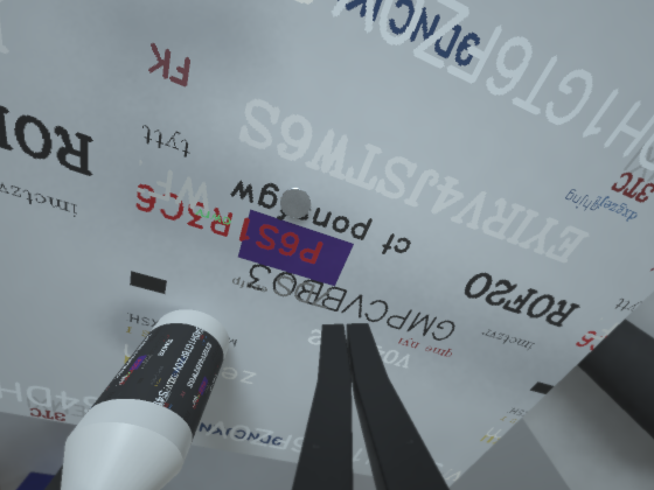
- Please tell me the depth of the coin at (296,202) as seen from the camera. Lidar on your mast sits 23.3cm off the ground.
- 17.1cm
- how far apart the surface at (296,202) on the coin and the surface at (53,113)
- 13.6cm
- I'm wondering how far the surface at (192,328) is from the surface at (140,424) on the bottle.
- 6.5cm
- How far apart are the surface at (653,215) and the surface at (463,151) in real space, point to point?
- 14.2cm
